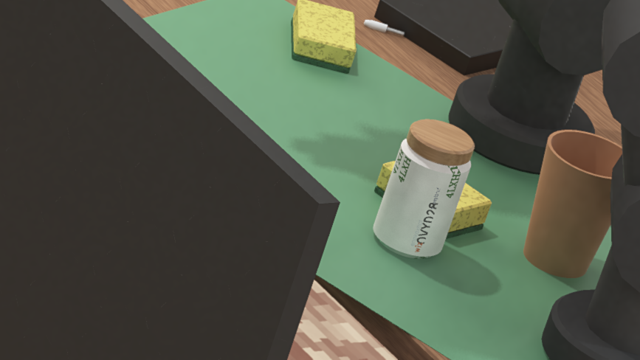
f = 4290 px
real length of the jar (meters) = 0.12
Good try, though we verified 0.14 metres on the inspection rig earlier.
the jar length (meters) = 0.14
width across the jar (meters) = 0.07
